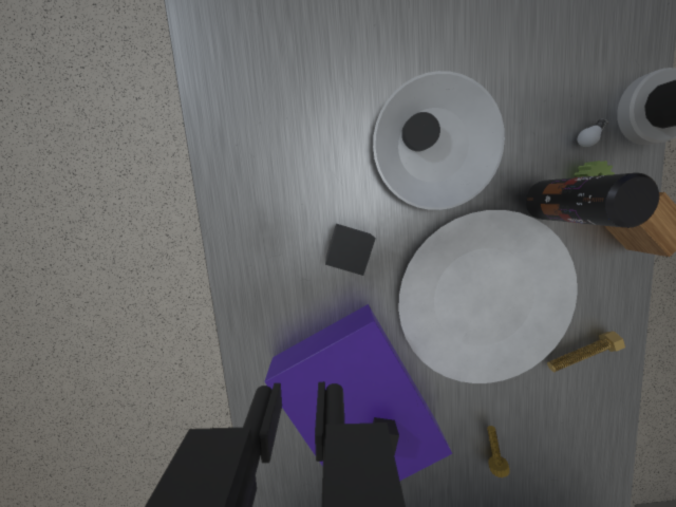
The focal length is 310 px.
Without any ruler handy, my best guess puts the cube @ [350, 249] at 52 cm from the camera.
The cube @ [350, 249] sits 39 cm from the camera.
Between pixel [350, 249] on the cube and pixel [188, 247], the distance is 109 cm.
